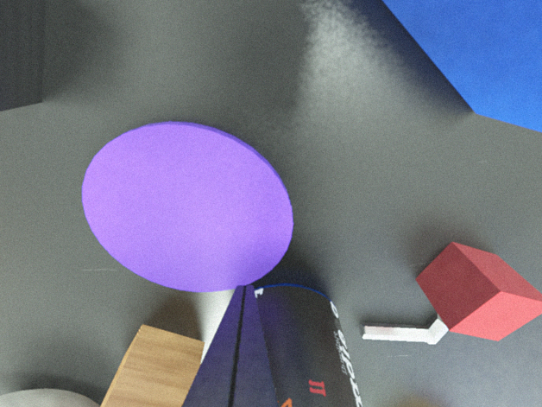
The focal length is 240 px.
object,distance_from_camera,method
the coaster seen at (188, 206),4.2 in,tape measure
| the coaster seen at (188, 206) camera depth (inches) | 4.2 |
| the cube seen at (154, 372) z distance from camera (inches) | 5.8 |
